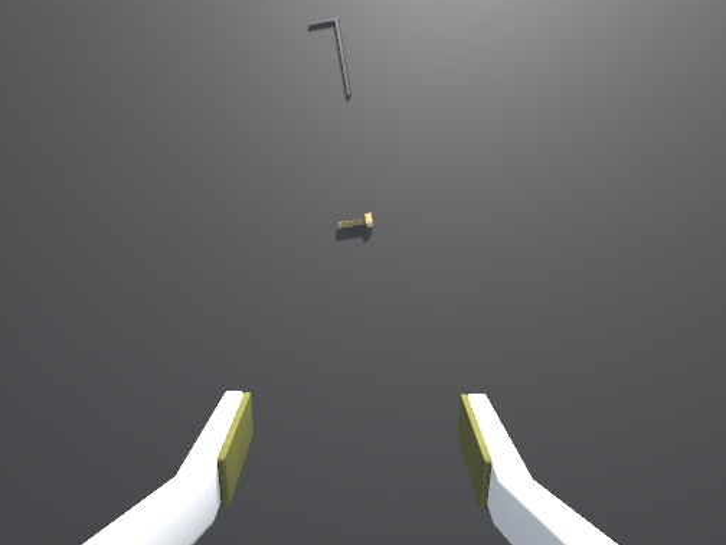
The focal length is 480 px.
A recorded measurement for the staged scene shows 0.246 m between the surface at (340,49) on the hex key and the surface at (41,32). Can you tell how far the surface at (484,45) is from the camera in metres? The camera is 0.376 m from the surface at (484,45).
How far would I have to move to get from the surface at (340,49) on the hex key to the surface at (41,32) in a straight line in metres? It comes to 0.246 m.
